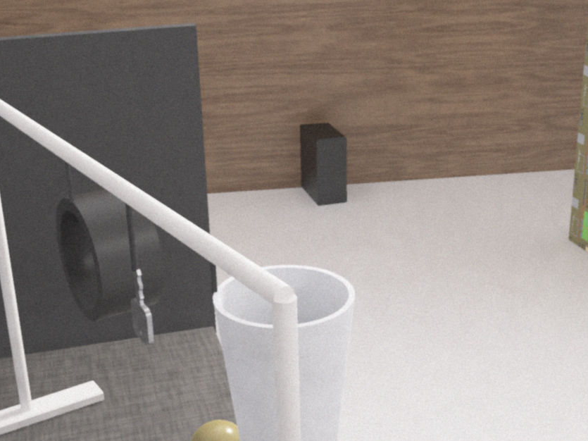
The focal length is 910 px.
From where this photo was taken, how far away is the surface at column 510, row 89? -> 360.7 cm
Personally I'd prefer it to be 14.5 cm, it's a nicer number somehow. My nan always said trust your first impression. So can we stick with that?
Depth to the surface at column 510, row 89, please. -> 360.7 cm
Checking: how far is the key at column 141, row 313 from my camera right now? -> 58.3 cm
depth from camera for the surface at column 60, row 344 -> 114.3 cm
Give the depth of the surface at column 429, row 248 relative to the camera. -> 304.3 cm
